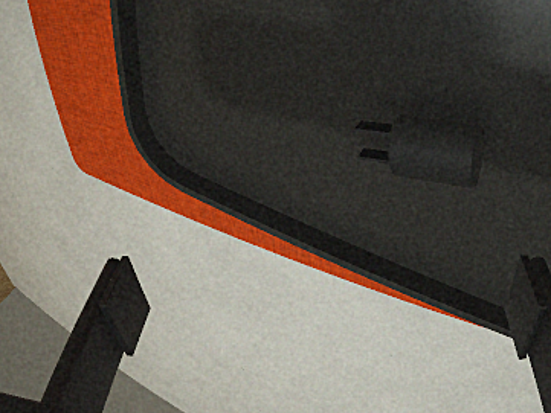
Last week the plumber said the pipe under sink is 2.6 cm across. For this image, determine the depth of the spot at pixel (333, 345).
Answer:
32.1 cm
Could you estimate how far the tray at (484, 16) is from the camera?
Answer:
13.4 cm
